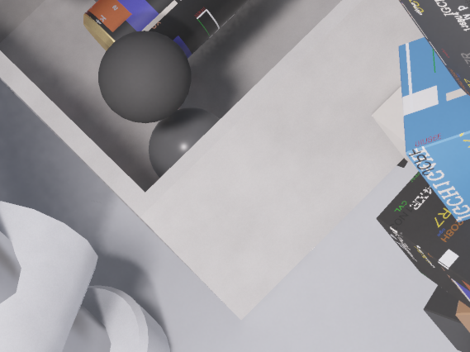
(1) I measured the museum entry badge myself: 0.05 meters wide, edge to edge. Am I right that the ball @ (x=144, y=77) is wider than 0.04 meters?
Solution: Yes.
